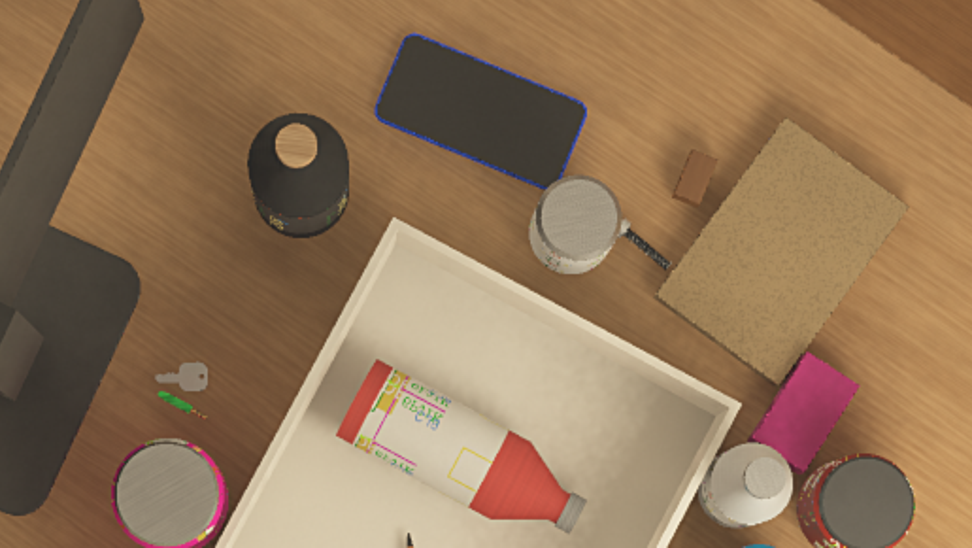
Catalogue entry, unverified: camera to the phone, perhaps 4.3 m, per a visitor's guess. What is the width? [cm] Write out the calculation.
Distance from the camera ≈ 322.4 cm
Opposite edges: (462, 156), (498, 68)
Size in pixels = sqrt((498 - 462)^2 + (156 - 68)^2) = 95 px
Focal length ≈ 4060 px
Physical size = distance from the camera * size in pixels / focal length = 322.4 * 95 / 4060 = 7.5 cm
